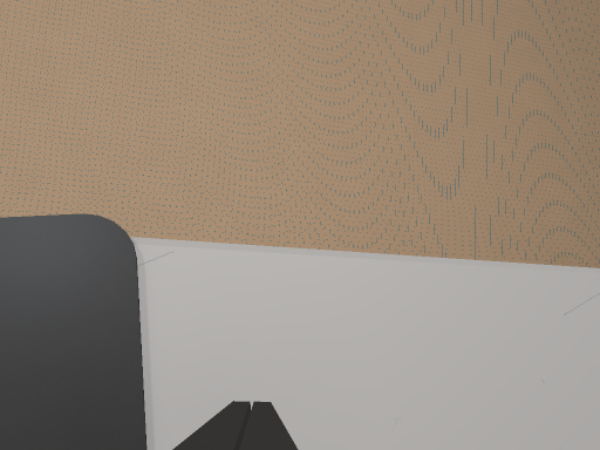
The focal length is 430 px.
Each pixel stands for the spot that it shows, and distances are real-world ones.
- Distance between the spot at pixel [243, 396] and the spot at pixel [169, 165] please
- 0.683 m
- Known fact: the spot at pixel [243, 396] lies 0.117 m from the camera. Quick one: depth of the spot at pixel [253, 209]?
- 0.781 m
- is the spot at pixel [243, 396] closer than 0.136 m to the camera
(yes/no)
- yes
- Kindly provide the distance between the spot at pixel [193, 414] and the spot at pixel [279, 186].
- 0.696 m
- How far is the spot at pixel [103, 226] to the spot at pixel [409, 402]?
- 0.101 m
